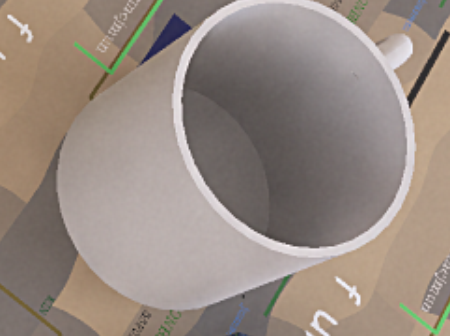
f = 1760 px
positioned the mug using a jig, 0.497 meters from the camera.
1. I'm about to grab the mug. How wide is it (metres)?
0.063
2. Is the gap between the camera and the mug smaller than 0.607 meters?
yes
